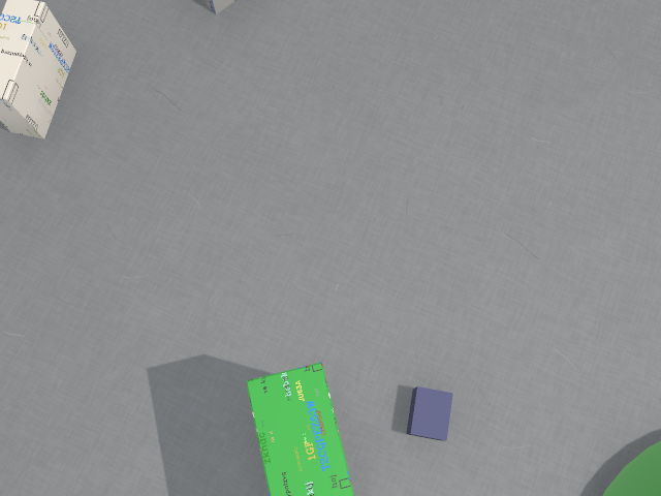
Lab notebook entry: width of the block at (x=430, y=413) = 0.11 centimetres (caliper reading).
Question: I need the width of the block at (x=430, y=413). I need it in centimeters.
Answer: I think there's been a mix-up: it looks like 2.7 centimetres, not 0.11 centimetres.

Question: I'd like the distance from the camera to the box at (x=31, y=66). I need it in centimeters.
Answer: It's about 52 centimetres away.

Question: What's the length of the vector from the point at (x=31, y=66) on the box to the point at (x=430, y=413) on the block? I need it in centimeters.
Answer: About 39.4 centimetres.

